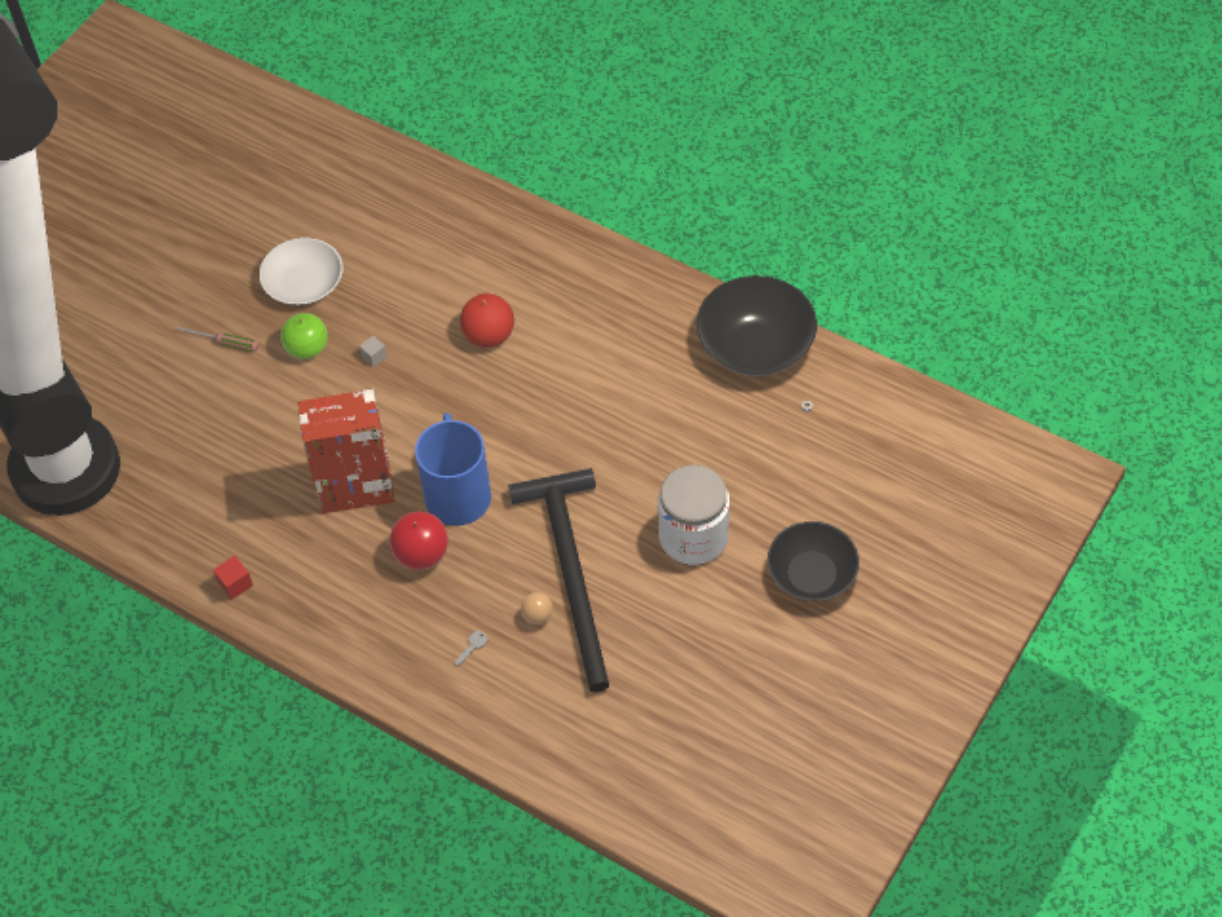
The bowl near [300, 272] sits 3 m from the camera.
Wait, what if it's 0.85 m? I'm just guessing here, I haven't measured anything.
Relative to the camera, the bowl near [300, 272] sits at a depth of 3 m.
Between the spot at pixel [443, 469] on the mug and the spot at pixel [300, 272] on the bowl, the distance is 0.4 m.
